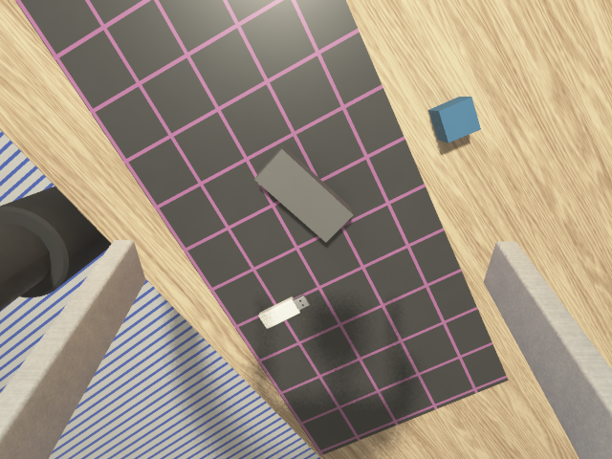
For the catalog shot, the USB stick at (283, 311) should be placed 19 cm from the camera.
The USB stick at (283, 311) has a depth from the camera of 38.9 cm.
